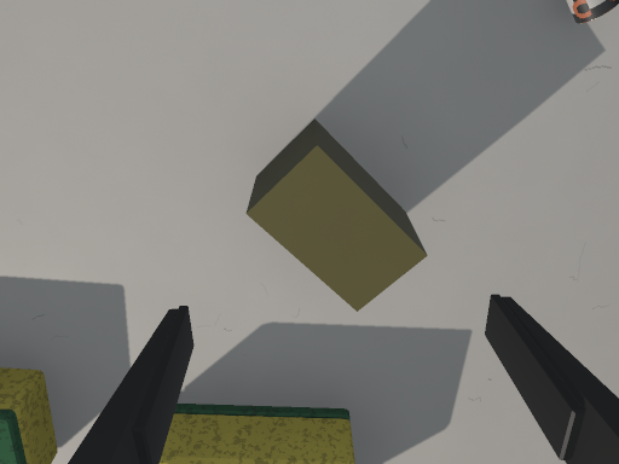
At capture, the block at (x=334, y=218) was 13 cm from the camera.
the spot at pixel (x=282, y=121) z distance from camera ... 15.1 cm.
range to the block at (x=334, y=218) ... 13 cm.
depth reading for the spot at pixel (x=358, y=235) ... 13.2 cm.
